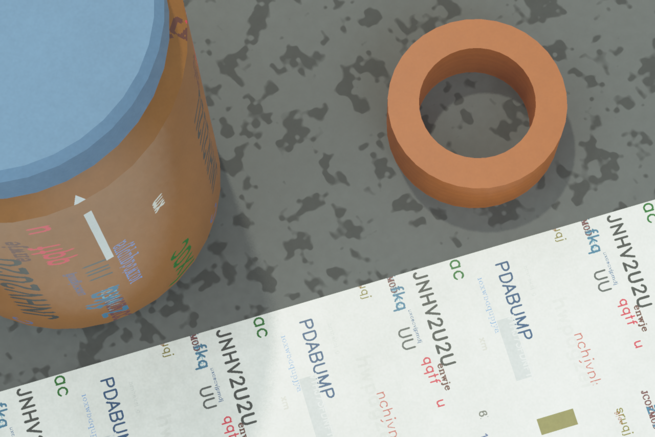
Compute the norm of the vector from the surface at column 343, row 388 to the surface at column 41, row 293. 9 centimeters
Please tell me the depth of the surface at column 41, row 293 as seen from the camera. 46.5 centimeters
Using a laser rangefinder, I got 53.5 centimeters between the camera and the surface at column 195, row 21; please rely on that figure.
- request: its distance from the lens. 53.5 centimeters
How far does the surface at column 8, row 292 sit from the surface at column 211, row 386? 6.7 centimeters
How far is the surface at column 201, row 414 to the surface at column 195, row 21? 11.5 centimeters
